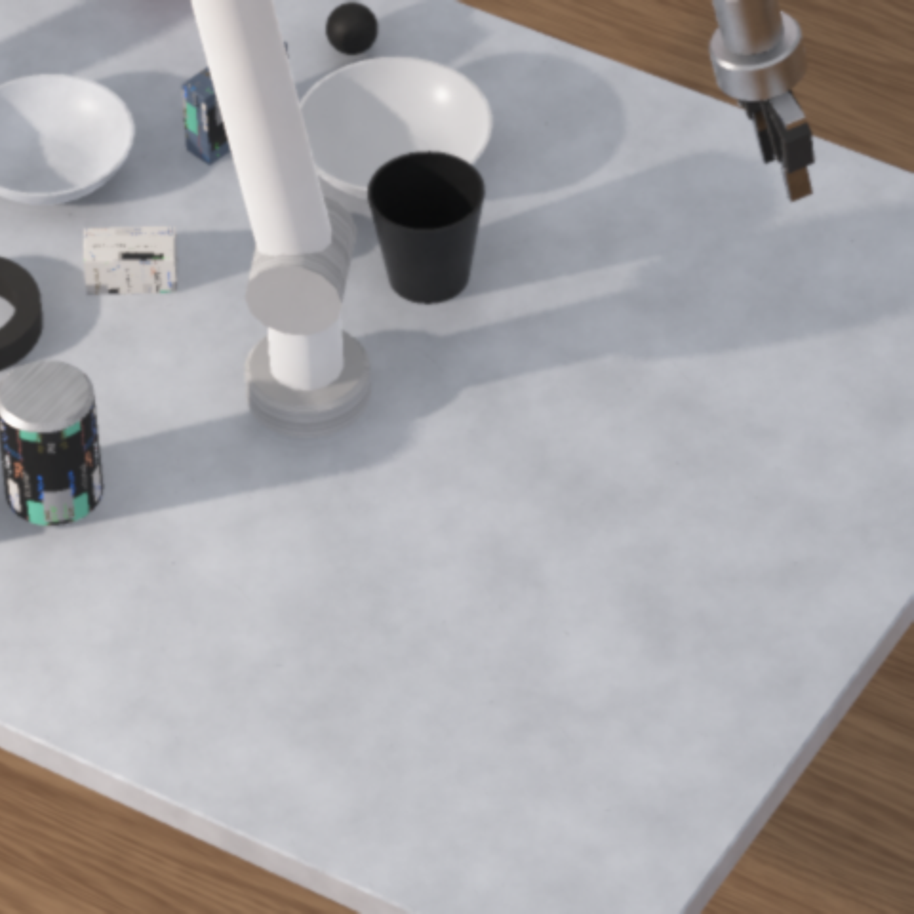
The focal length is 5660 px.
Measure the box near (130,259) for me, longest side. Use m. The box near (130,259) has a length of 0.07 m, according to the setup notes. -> 0.07 m
